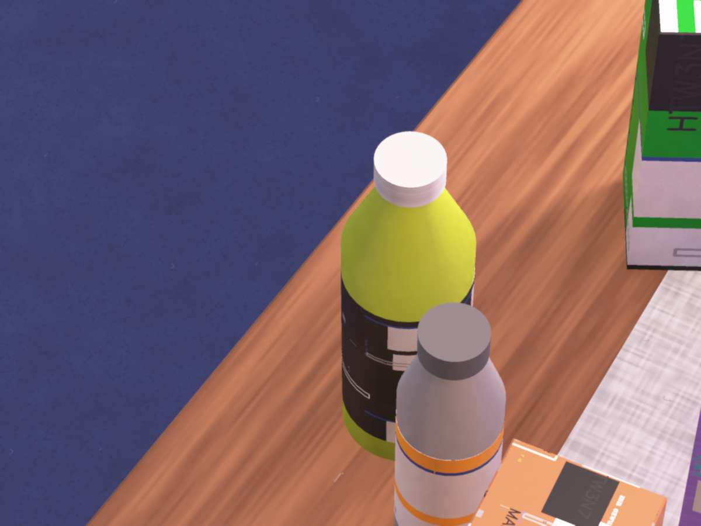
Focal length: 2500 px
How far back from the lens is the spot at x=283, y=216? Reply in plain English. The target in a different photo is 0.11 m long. The spot at x=283, y=216 sits 2.119 m from the camera.
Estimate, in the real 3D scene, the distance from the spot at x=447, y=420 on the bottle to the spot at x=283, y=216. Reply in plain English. The straight-line distance between the spot at x=447, y=420 on the bottle and the spot at x=283, y=216 is 1.097 m.
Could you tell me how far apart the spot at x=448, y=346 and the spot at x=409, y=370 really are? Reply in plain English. The segment joining the spot at x=448, y=346 and the spot at x=409, y=370 has a length of 0.036 m.
